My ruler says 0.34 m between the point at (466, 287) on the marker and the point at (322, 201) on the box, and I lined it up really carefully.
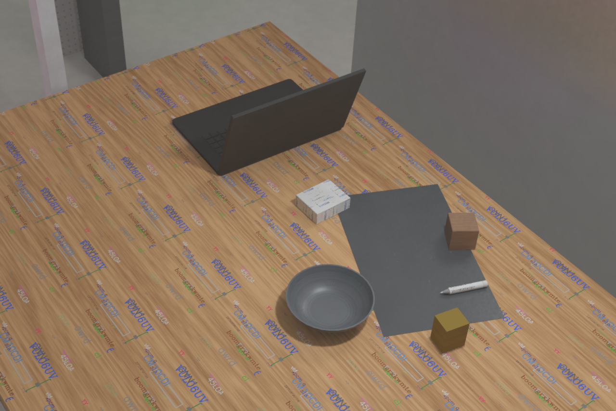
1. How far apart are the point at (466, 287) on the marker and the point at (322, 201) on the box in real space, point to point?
0.34 m
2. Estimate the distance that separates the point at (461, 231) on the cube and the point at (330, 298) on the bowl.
0.29 m
